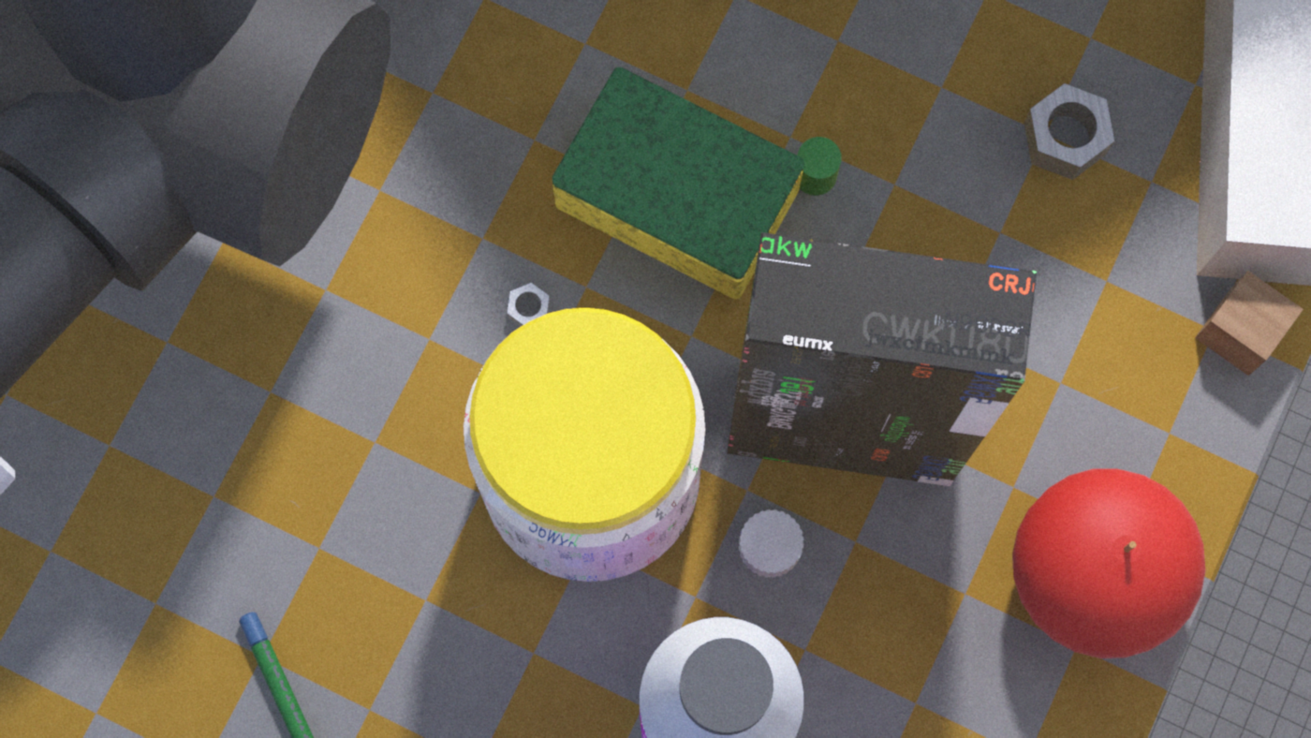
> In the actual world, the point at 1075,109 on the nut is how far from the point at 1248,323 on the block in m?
0.117 metres
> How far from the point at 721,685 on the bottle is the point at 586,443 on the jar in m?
0.118 metres
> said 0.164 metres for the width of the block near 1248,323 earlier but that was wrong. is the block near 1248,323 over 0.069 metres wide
no
